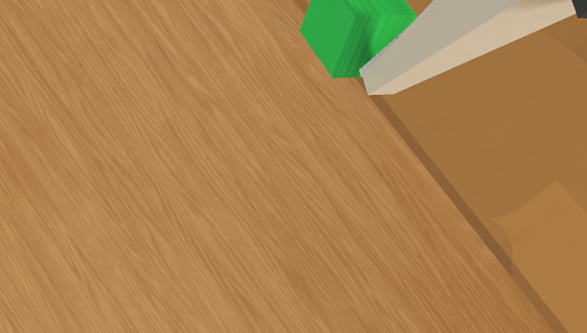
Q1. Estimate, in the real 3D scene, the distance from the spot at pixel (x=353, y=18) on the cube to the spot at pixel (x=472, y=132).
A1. About 31.3 centimetres

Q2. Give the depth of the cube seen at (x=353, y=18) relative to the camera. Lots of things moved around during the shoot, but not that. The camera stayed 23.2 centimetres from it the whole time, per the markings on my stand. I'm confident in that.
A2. 23.2 centimetres

